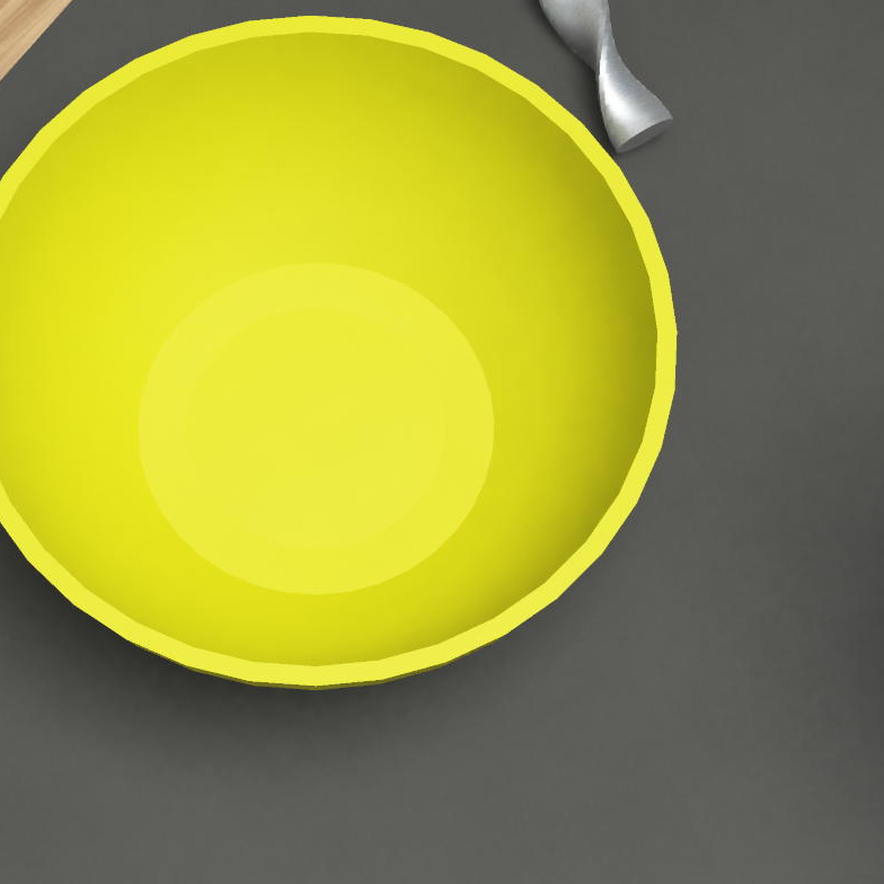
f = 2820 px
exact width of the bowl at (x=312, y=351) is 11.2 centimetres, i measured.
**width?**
11.2 centimetres

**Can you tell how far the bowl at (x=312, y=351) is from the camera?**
roughly 47.6 centimetres

